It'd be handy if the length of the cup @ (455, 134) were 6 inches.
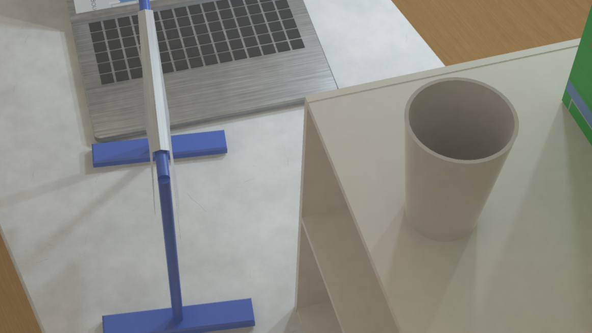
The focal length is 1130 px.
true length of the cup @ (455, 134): 4.9 inches.
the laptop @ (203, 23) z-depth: 58.2 inches.
